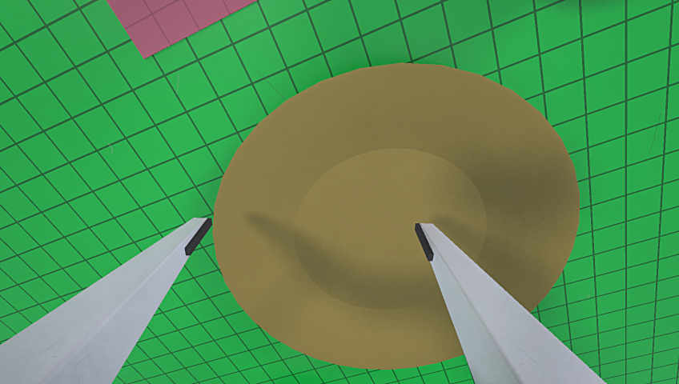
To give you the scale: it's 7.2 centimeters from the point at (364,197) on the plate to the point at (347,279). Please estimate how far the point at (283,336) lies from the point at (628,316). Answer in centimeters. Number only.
28.5
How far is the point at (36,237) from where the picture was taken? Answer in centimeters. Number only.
23.4
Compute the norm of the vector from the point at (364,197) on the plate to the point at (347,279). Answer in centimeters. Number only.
7.2
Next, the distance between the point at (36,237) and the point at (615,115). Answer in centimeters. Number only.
39.9
